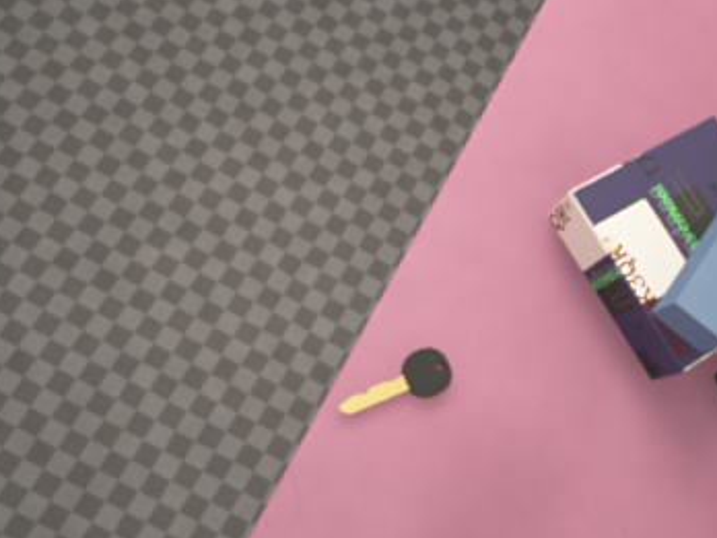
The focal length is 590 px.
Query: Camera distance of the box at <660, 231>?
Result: 24.7 centimeters
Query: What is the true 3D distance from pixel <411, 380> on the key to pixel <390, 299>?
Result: 3.6 centimeters
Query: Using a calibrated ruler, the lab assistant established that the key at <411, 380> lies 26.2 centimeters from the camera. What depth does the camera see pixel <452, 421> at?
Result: 26.1 centimeters
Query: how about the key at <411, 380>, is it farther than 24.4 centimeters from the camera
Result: Yes
